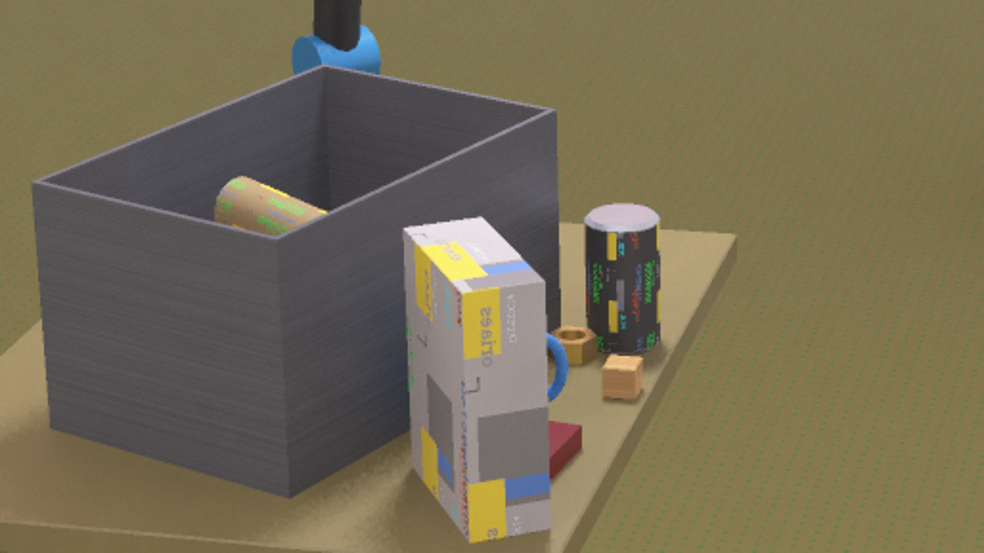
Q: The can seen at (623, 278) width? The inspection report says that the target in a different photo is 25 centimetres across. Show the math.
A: Depth ~ 271.9 cm
Opposite edges: (586, 279), (659, 279)
Span in pixels = 659 - 586 = 73 px
Focal length ~ 3090 px
Real span = depth * span in pixels / focal length = 271.9 * 73 / 3090 = 6.4 cm
